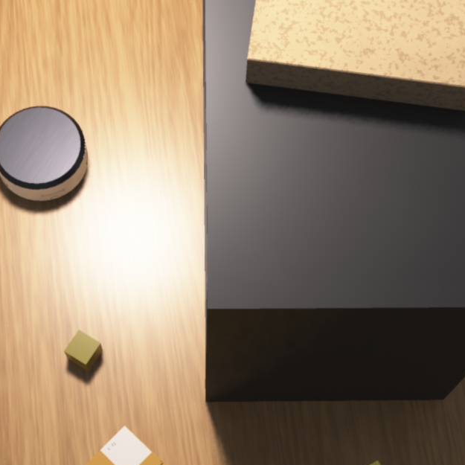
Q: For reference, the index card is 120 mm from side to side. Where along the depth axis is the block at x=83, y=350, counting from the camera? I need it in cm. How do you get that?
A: True size ≈ 2.7 cm
Edge pixels: (70, 341), (96, 358)
Apparent size = √((96 - 70)² + (358 - 341)²) = 31 px
Focal length ≈ 1080 px
Distance from the camera = focal length × true size / apparent size = 1080 × 2.7 / 31 = 94.1 cm
